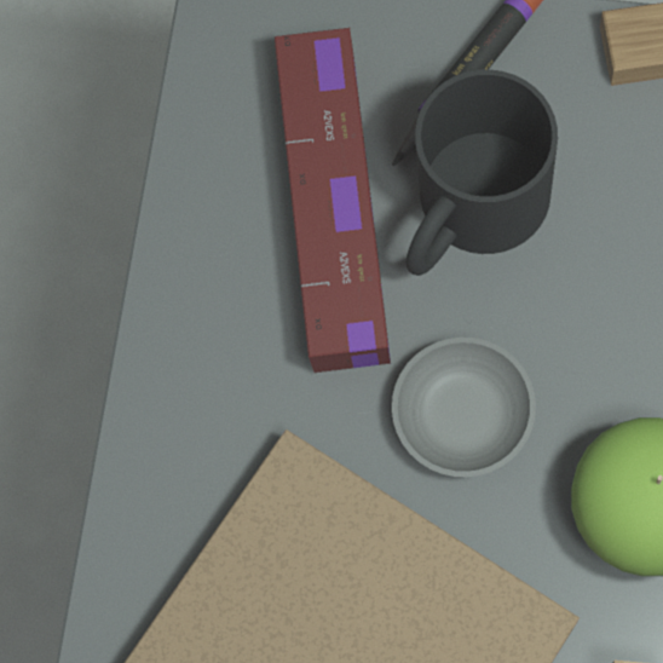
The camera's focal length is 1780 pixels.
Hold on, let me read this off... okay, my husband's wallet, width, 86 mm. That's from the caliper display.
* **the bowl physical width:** 77 mm
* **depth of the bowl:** 965 mm
